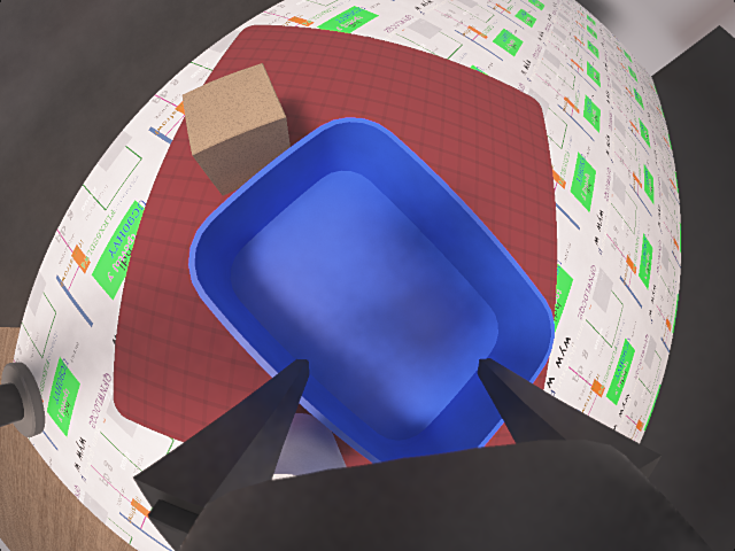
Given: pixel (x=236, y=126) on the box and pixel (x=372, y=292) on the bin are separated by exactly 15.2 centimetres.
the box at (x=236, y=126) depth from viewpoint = 14.9 centimetres
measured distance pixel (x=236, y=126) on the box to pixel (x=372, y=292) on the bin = 15.2 centimetres
